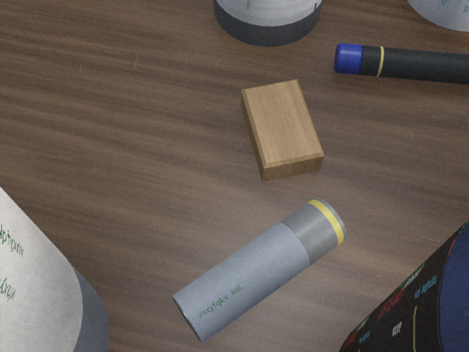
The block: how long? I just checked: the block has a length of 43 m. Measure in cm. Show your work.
43 m can't be right, so I'll go by the picture.
Depth ≈ 23.1 cm
Endpoints: (269, 84), (295, 175)
Size in the image = √((295 − 269)² + (175 − 84)²) = 95 px
Focal length ≈ 520 px
Physical size = depth × size in the image ÷ focal length = 23.1 × 95 ÷ 520 = 4.2 cm
